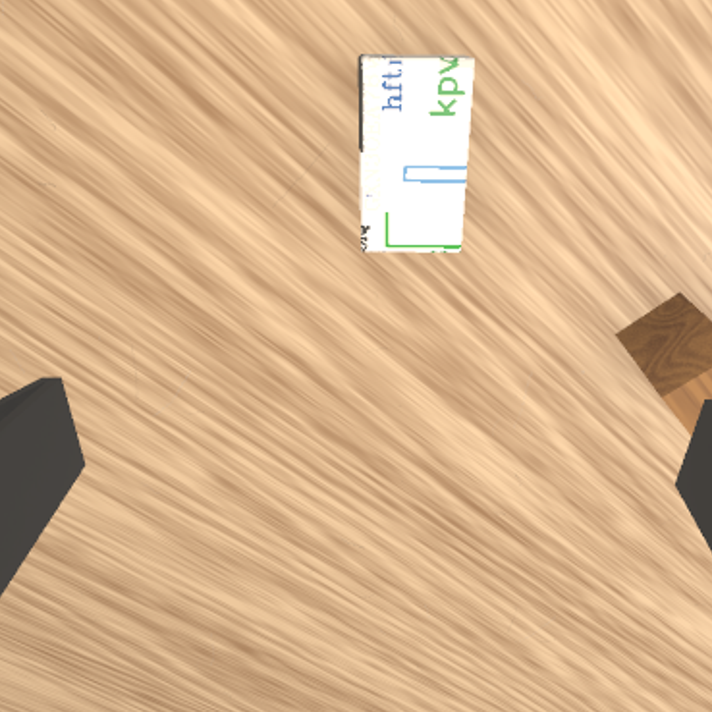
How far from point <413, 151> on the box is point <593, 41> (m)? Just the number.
0.072
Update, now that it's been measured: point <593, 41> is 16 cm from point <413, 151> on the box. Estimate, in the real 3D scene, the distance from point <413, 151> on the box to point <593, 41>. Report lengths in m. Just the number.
0.16
